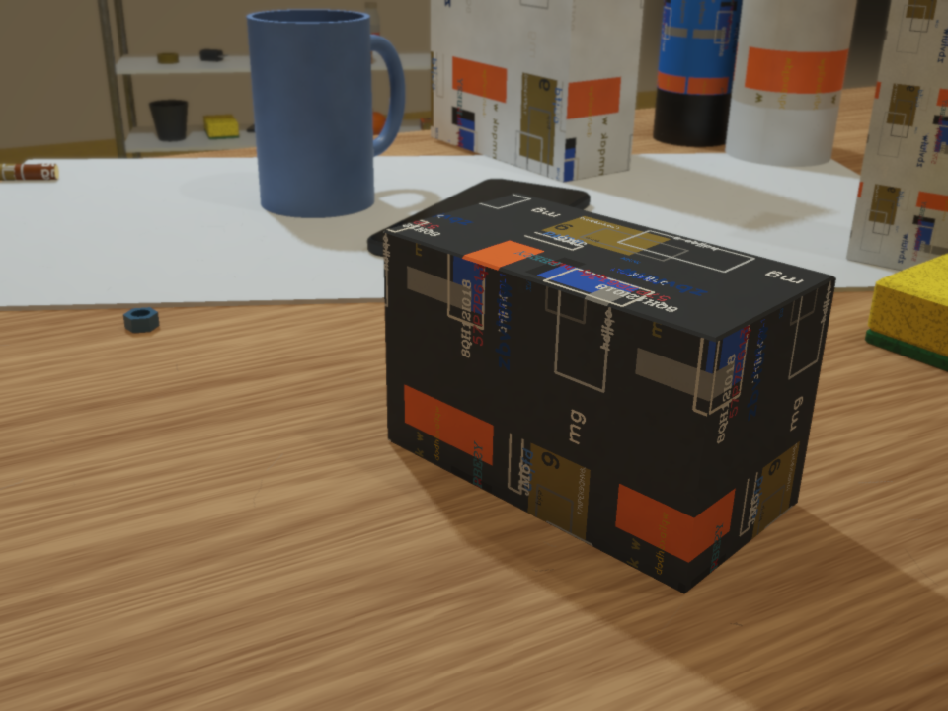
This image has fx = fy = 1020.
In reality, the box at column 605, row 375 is 5 inches wide.
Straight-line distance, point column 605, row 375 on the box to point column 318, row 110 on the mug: 14 inches.
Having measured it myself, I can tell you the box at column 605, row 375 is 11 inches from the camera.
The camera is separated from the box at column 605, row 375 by 11 inches.
